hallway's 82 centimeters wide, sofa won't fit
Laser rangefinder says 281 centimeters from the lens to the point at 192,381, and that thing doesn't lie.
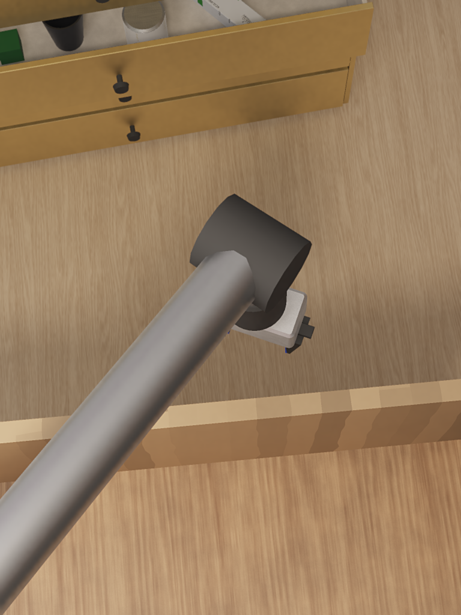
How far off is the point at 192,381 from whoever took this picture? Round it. It's 281 centimeters.
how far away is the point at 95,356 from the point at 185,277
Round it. I get 30 centimeters.
